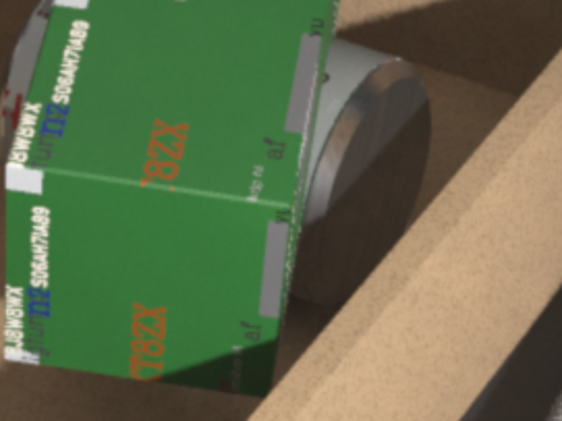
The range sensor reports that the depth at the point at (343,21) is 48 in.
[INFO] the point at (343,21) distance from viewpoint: 48 in
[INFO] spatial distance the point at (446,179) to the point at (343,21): 4.2 in
